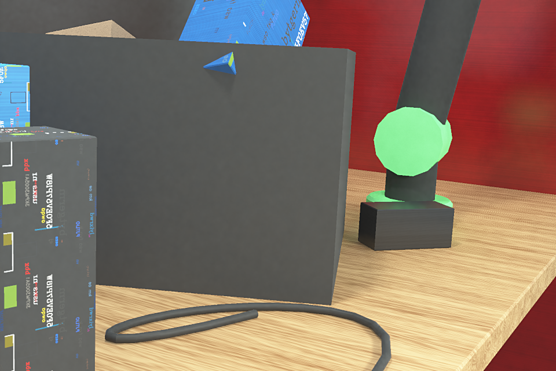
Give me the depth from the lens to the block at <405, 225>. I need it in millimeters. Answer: 851 mm.
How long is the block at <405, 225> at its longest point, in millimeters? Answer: 108 mm.
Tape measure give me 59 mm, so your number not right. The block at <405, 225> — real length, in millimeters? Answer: 59 mm.
